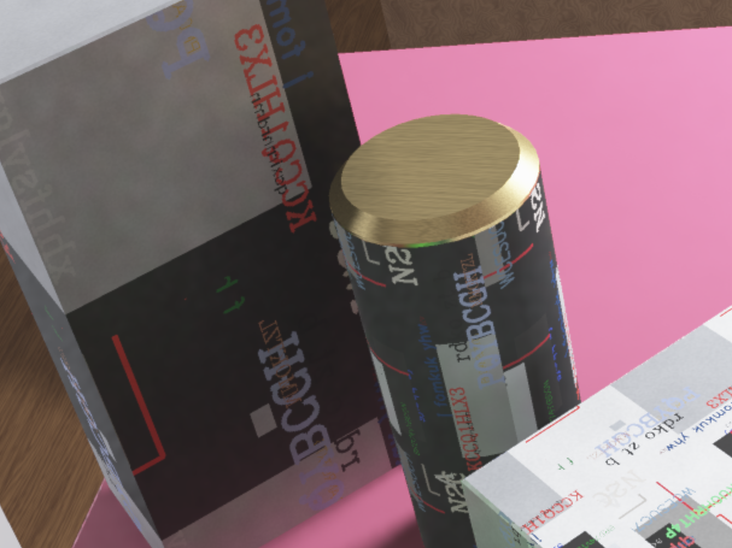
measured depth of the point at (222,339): 442 millimetres
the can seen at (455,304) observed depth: 383 millimetres
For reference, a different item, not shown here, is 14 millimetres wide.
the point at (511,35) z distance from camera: 1365 millimetres
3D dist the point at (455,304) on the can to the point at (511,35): 1010 millimetres
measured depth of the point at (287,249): 440 millimetres
